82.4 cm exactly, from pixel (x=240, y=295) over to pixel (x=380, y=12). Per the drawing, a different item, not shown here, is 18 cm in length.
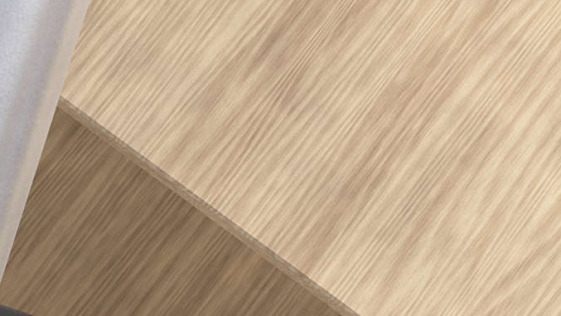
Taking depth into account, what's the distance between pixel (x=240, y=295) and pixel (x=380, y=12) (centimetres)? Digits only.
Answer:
82.4
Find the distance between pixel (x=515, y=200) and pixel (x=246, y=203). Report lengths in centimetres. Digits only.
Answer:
18.5
